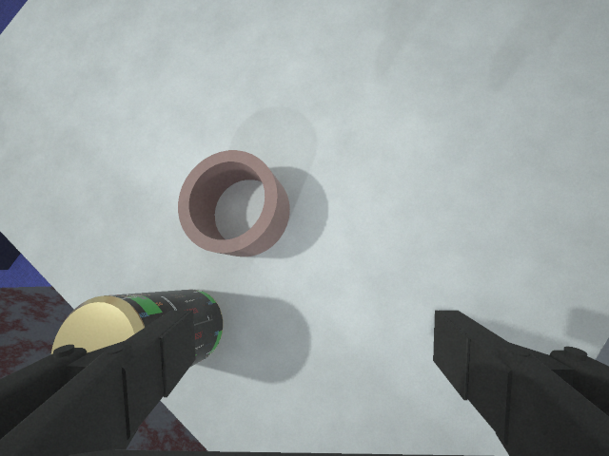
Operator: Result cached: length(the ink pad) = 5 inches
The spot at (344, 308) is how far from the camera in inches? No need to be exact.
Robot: 10
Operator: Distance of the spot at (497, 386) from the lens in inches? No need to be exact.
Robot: 3
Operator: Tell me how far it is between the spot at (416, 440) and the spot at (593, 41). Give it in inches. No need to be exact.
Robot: 16
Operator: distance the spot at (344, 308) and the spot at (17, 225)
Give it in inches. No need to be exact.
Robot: 17
